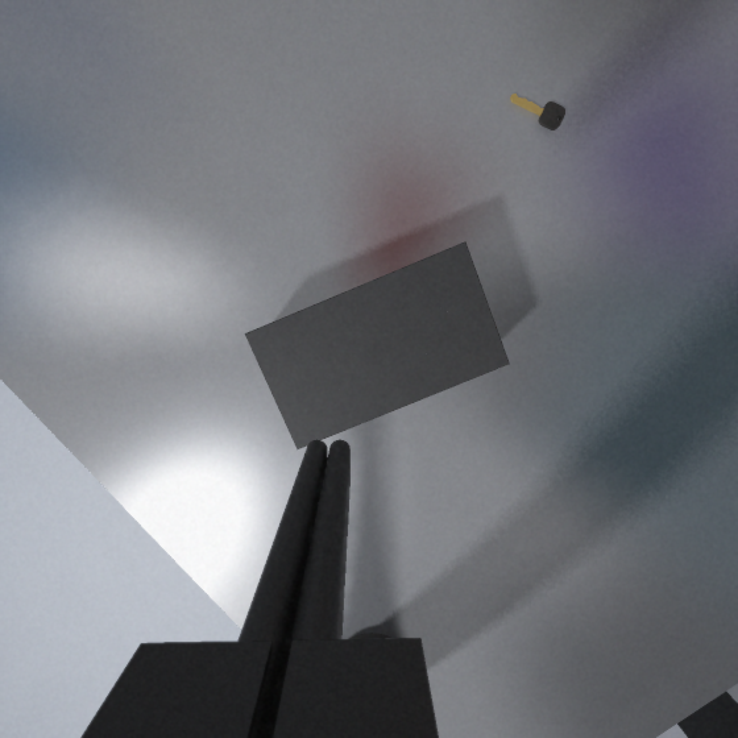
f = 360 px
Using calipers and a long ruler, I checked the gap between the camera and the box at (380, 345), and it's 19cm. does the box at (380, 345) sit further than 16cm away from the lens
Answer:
yes
